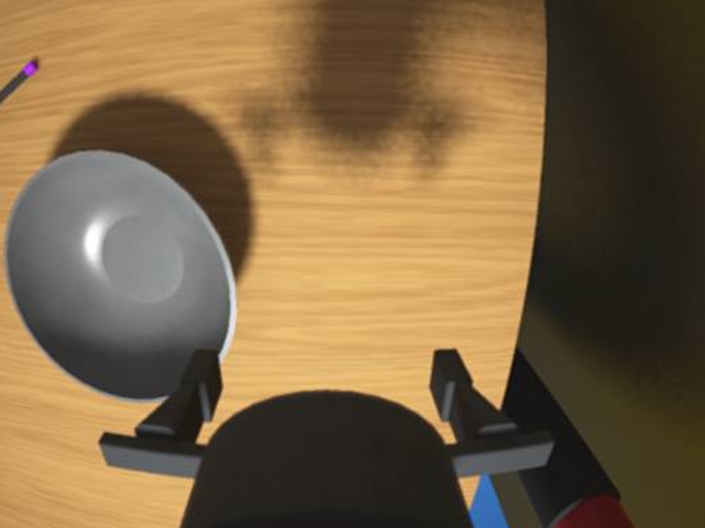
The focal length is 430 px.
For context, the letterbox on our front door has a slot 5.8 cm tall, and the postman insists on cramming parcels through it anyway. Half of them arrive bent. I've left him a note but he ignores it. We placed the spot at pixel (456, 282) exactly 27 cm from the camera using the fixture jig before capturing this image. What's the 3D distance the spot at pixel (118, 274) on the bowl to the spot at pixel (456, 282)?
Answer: approx. 22.1 cm
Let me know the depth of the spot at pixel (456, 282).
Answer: 27 cm
